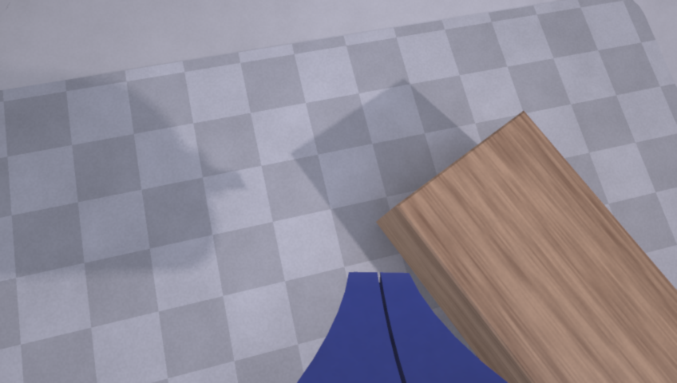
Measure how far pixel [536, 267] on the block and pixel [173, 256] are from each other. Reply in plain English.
The distance is about 11.4 cm.
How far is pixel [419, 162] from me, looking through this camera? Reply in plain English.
Looks like 14.9 cm.
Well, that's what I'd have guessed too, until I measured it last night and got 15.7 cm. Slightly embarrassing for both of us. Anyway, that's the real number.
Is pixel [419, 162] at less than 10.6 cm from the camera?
no
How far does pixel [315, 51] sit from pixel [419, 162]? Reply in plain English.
6.3 cm
